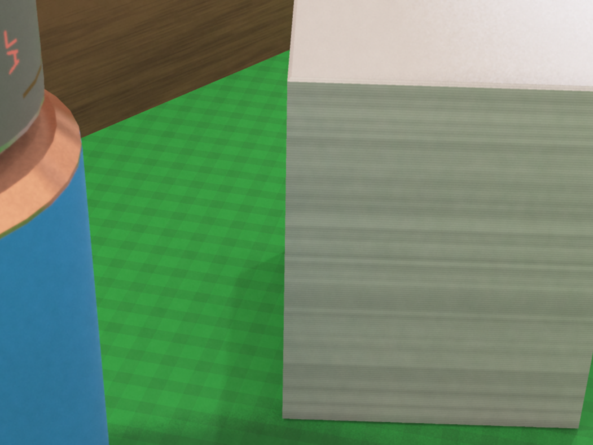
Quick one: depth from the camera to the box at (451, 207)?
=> 28.4cm
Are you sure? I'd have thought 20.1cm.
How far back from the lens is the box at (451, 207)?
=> 28.4cm
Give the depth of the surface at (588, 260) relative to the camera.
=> 29.1cm
